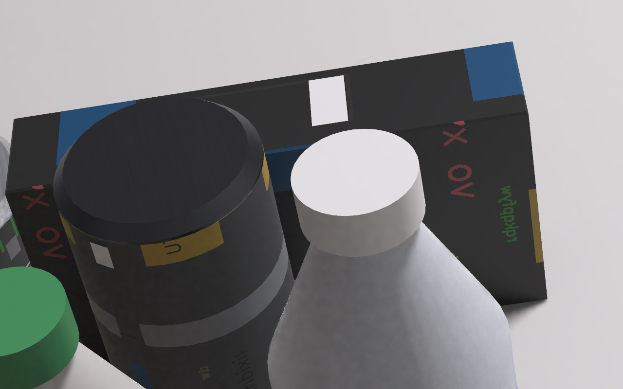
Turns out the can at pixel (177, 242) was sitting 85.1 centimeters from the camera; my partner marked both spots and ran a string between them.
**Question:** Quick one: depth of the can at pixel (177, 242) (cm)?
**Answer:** 85.1 centimetres

